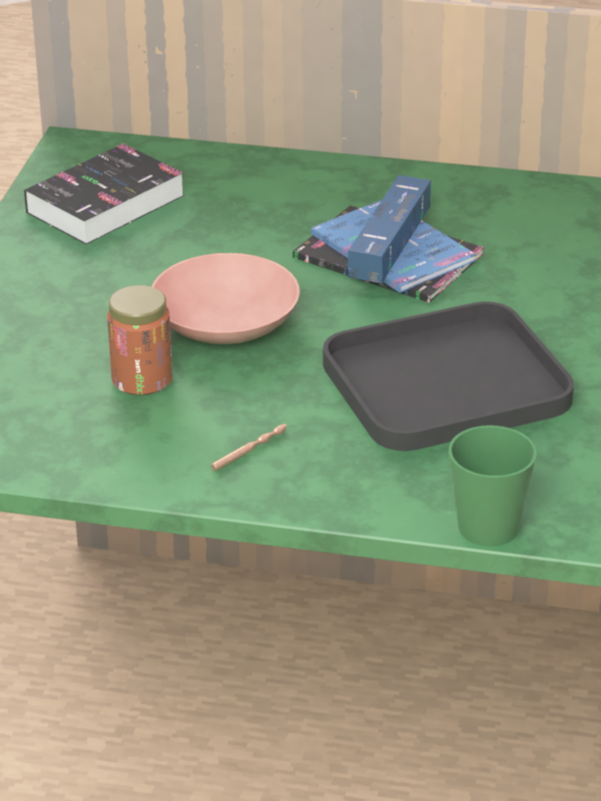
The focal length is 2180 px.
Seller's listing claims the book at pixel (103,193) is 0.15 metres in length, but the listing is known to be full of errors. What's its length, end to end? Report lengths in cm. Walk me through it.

Distance from the camera ~ 289.9 cm
Endpoints: (44, 222), (167, 164)
Apparent span = sqrt((167 - 44)**2 + (222 - 164)**2) = 136 px
Physical span = distance from the camera * apparent span / focal length = 289.9 * 136 / 2180 = 18.1 cm
